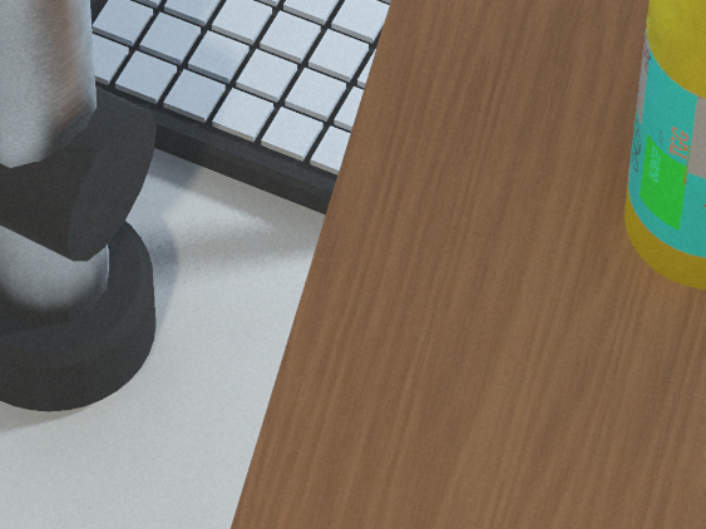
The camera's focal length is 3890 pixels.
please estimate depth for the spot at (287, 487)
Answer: roughly 999 mm
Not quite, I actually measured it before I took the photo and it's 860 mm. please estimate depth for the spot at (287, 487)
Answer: 860 mm
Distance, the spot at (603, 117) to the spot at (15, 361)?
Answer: roughly 250 mm
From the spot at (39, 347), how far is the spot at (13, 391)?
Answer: roughly 21 mm
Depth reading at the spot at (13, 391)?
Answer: roughly 1117 mm
